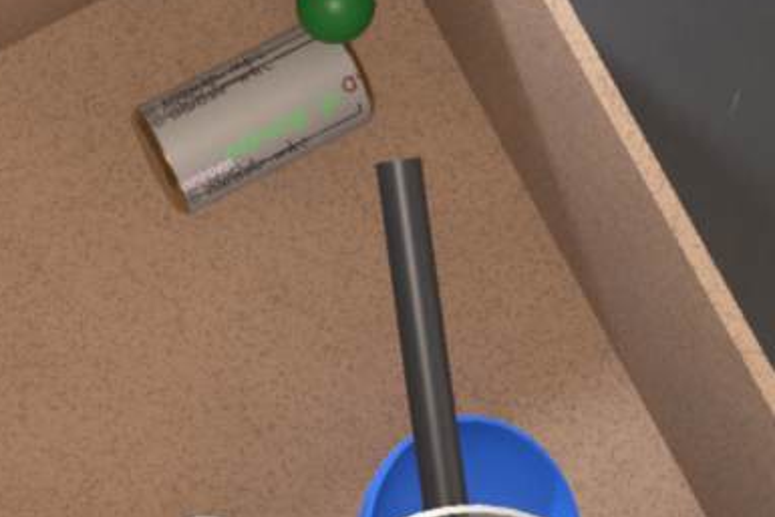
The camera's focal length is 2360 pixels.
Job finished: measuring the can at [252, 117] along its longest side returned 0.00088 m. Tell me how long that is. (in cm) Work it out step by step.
0.00088 m can't be right, so I'll go by the picture.
Distance ≈ 126.9 cm
Opposite edges: (152, 166), (360, 59)
Size in the image = sqrt((360 - 152)^2 + (166 - 59)^2) = 234 px
True size = distance * size in the image / focal length = 126.9 * 234 / 2360 = 12.6 cm
